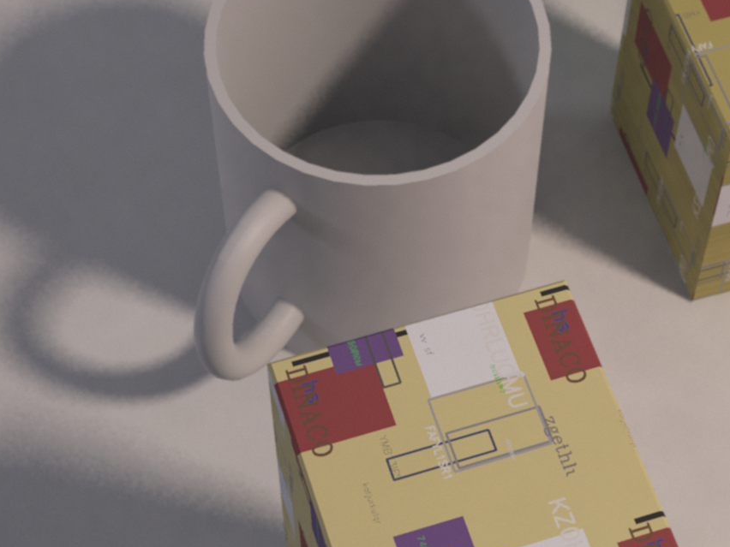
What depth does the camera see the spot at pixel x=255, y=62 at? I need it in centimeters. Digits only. 58.1
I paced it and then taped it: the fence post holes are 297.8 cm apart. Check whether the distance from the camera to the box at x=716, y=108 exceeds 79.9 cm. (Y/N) N
